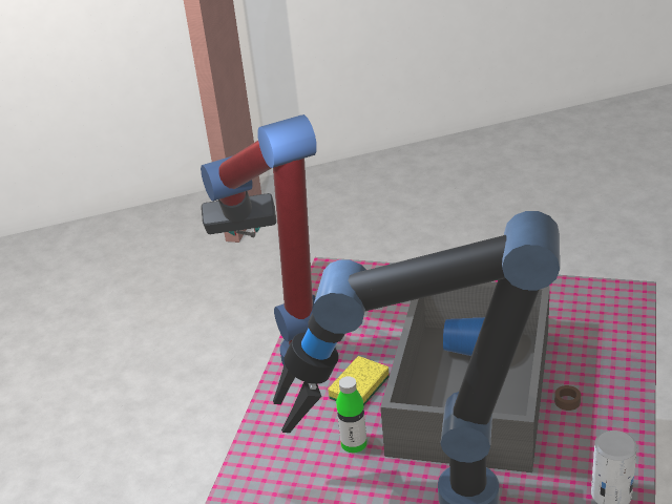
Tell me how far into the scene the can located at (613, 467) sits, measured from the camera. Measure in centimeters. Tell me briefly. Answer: Depth: 169 centimeters.
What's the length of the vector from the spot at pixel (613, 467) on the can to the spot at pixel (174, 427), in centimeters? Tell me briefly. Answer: Looks like 166 centimeters.
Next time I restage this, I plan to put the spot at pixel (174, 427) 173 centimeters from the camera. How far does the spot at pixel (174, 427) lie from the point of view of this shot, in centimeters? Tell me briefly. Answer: About 307 centimeters.
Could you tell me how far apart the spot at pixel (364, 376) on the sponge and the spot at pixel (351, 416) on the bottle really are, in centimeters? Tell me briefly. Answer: I get 19 centimeters.
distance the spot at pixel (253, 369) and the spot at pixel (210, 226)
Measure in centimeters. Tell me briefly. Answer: approx 117 centimeters
